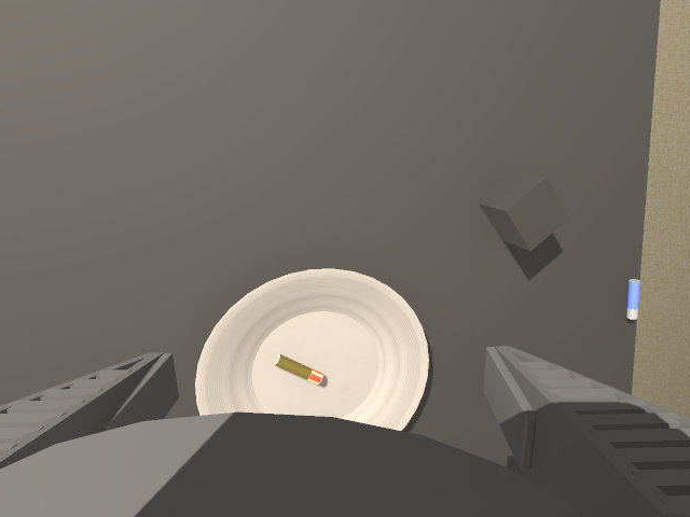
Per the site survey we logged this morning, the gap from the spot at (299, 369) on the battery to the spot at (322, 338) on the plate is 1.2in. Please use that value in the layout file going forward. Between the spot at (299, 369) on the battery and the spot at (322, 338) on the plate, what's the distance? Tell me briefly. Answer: 1.2in, going by the figure you gave.
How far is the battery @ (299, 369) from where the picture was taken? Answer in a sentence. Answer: The camera is 13.4in from the battery @ (299, 369).
